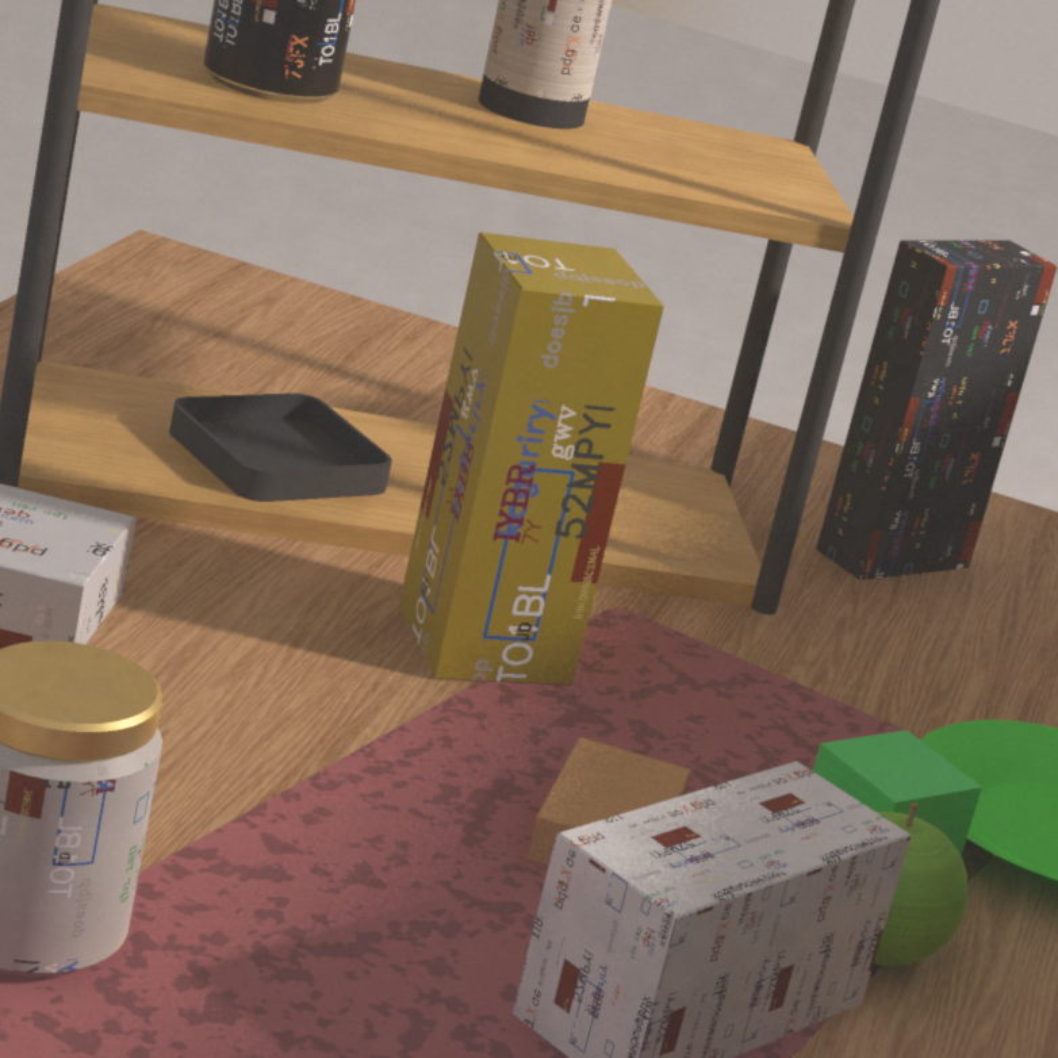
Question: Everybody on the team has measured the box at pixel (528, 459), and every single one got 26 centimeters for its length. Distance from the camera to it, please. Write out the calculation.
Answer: True size = 26.0 cm (your figure)
Edge pixels: (483, 680), (576, 243)
Size in pixels = √((576 − 483)² + (680 − 243)²) = 447 px
Focal length ≈ 2720 px
Distance from the camera = focal length × true size ÷ size in pixels = 2720 × 26.0 ÷ 447 = 158.2 cm
